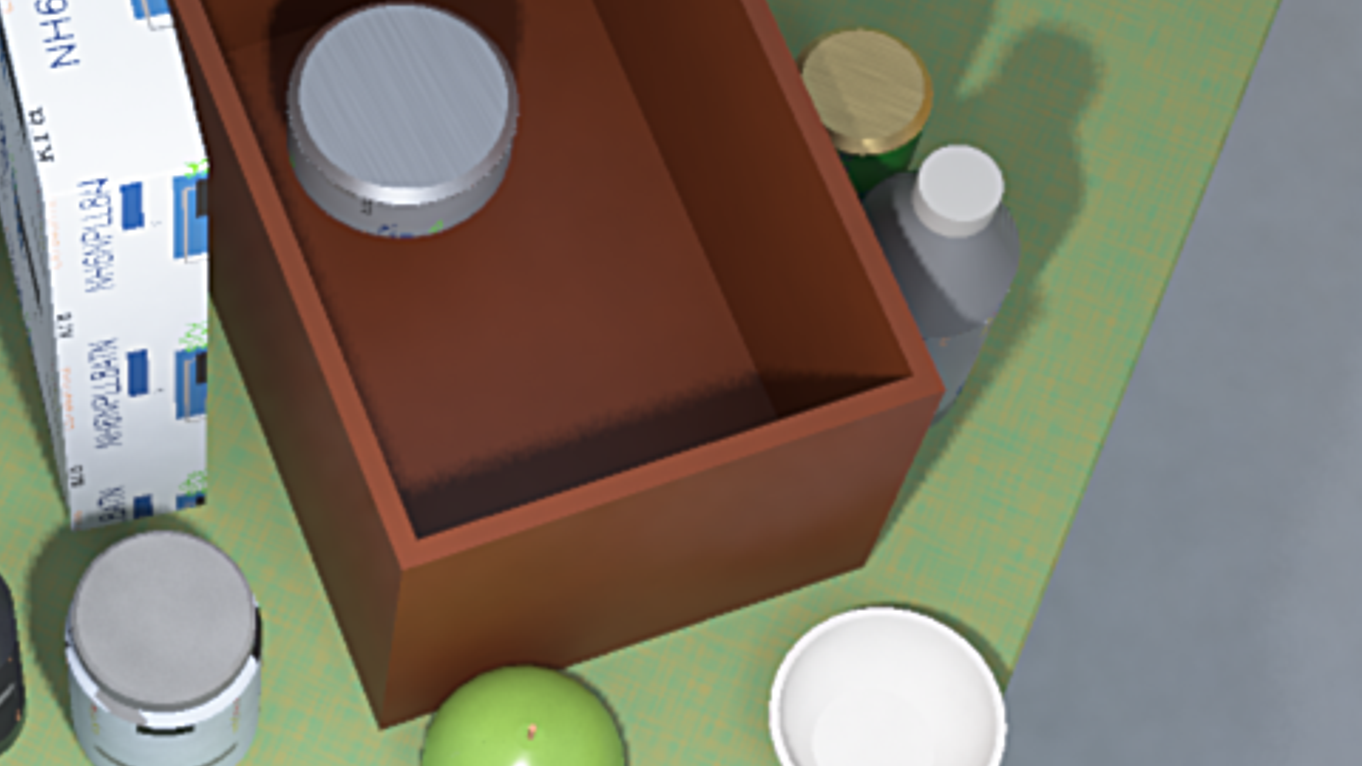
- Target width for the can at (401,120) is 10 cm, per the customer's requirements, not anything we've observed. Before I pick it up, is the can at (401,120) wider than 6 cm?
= yep
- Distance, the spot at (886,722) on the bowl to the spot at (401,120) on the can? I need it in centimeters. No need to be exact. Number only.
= 29
